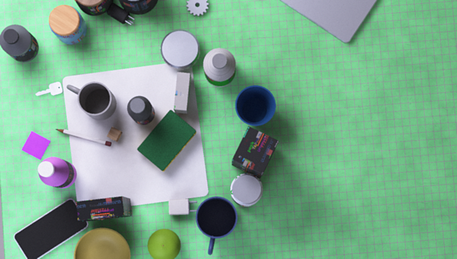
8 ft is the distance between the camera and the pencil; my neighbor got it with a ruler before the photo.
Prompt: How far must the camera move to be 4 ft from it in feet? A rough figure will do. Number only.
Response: 4

